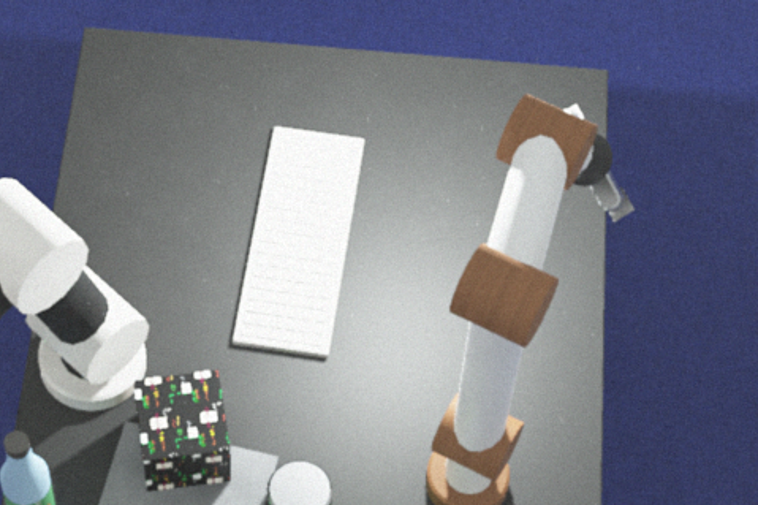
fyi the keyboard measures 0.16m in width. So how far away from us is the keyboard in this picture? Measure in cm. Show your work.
True size ≈ 16.0 cm (given)
Edges: (254, 234), (344, 249)
Size in the image = √((344 - 254)² + (249 - 234)²) = 91 px
Focal length ≈ 1950 px
Depth = focal length × true size / size in the image = 1950 × 16.0 / 91 = 342.9 cm
